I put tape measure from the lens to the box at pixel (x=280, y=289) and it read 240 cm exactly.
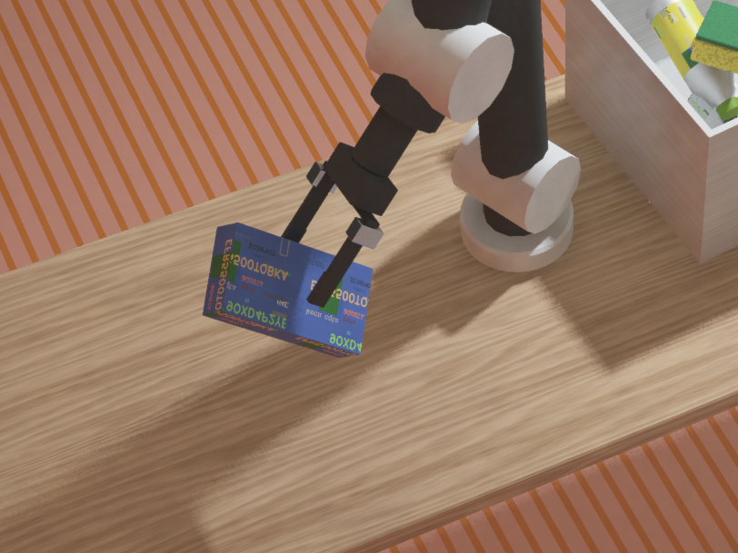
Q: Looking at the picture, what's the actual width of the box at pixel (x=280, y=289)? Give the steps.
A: Depth = 240.0 cm (your figure)
Edge pixels: (274, 336), (302, 245)
Size in the image = √((302 − 274)² + (336 − 245)²) = 95 px
Focal length ≈ 2480 px
Actual size = depth × size in the image ÷ focal length = 240.0 × 95 ÷ 2480 = 9.2 cm
